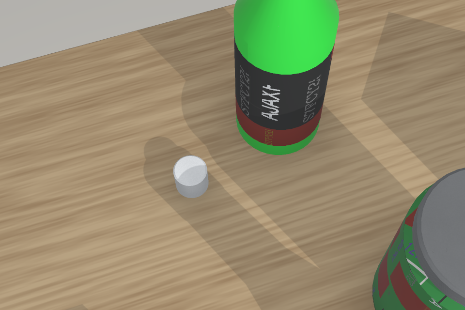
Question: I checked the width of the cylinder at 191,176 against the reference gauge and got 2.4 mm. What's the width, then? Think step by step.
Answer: 2.4 mm can't be right, so I'll go by the picture.
Distance ≈ 50.5 cm
Edges: (174, 178), (207, 174)
Size in pixels = √((207 − 174)² + (178 − 174)²) = 33 px
Focal length ≈ 690 px
Real size = distance × size in pixels ÷ focal length = 50.5 × 33 ÷ 690 = 2.4 cm
